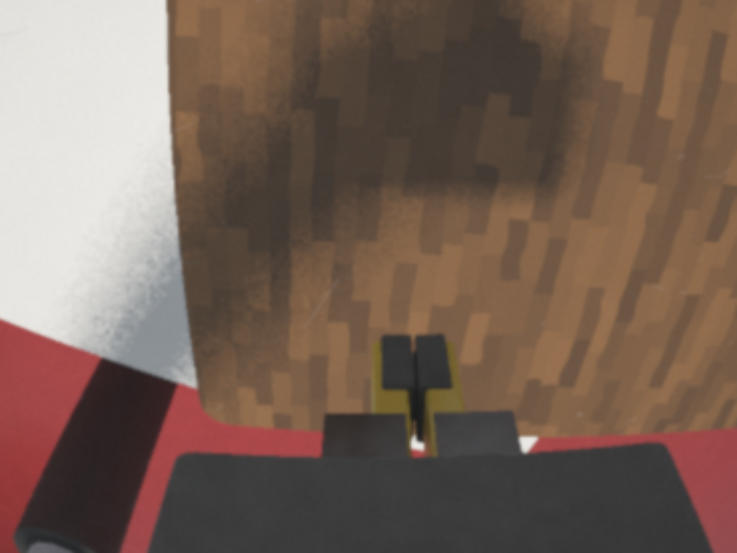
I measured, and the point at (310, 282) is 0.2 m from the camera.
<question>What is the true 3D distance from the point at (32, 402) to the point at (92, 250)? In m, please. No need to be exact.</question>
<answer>1.1</answer>
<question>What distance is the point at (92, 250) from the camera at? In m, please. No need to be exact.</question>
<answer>0.19</answer>
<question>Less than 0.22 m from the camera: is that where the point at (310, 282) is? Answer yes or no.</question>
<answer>yes</answer>
